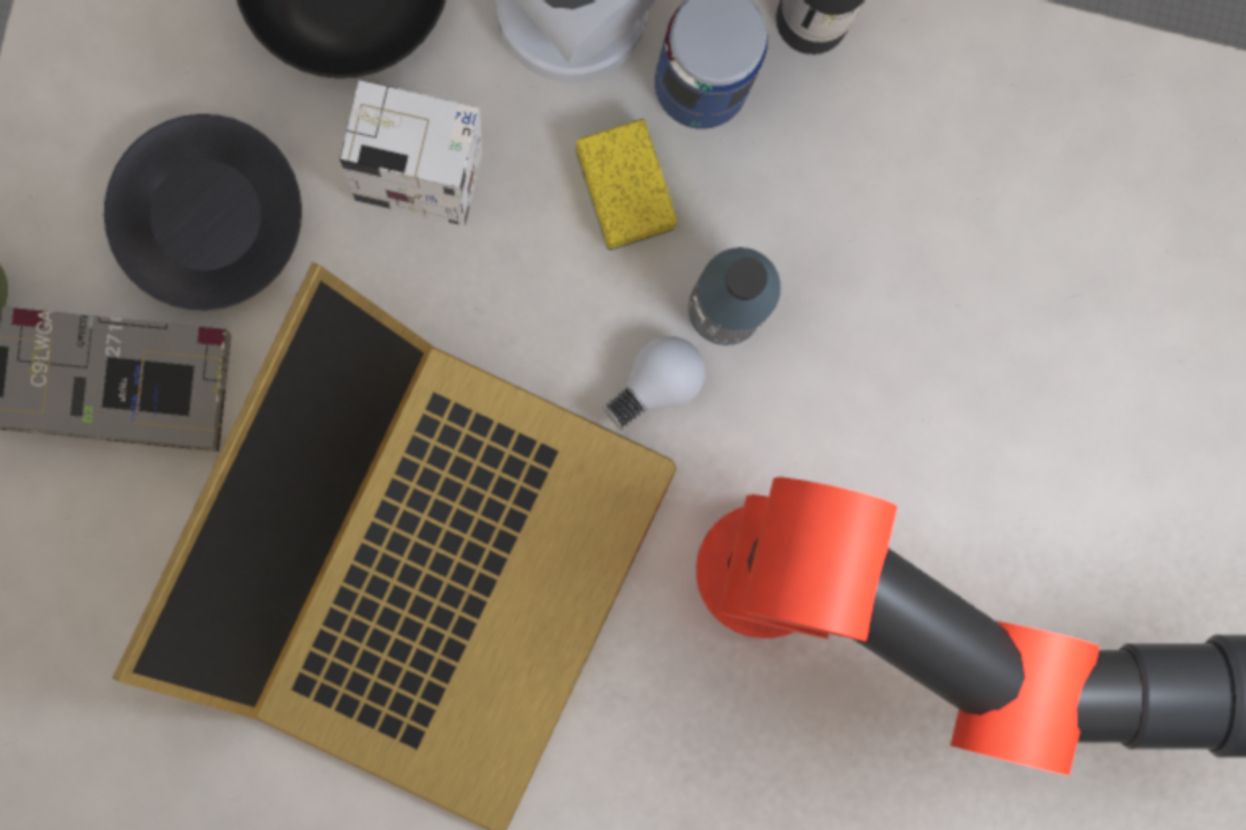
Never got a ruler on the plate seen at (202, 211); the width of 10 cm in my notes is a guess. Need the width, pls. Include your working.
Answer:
Distance from the camera ≈ 171.8 cm
Endpoints: (104, 211), (301, 211)
Size in pixels = 301 - 104 = 197 px
Focal length ≈ 2150 px
Physical size = distance from the camera * size in pixels / focal length = 171.8 * 197 / 2150 = 15.7 cm
